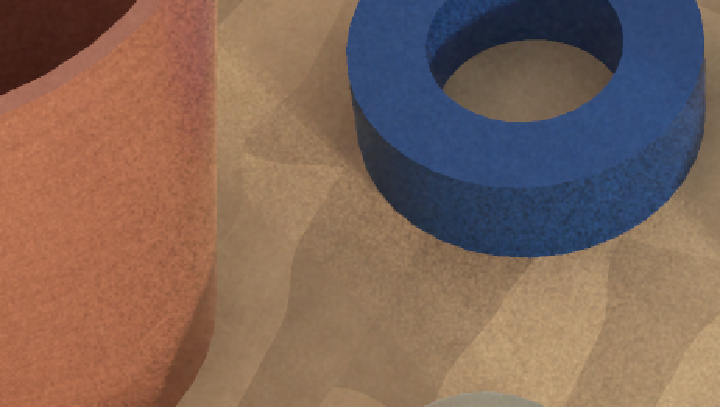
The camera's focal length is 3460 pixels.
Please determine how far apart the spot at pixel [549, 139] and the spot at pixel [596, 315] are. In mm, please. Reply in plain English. My estimate is 29 millimetres.
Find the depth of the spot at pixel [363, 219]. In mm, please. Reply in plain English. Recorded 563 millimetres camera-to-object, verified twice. That's 563 millimetres.
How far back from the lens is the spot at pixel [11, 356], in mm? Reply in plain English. It's 502 millimetres away.
